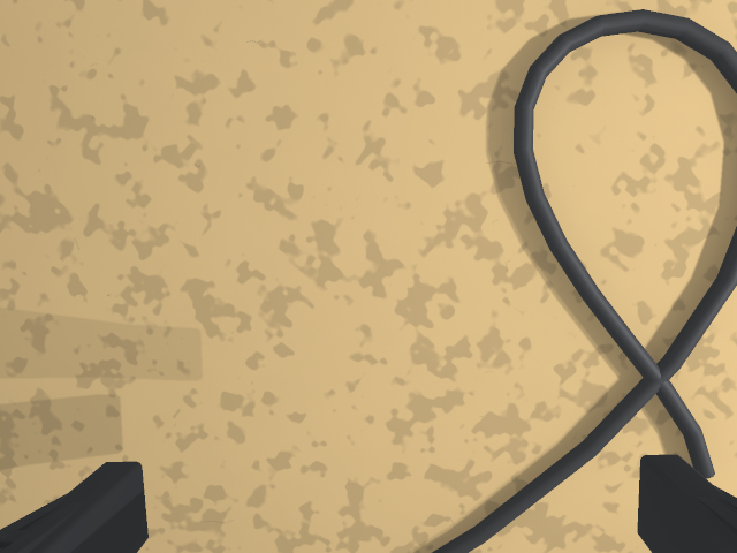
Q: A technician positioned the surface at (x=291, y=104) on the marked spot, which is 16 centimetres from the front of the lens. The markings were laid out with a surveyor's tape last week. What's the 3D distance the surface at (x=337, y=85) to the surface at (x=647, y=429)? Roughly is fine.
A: Approx. 16 centimetres
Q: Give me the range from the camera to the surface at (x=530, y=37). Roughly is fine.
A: Approx. 15 centimetres
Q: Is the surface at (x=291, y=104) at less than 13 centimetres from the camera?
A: No
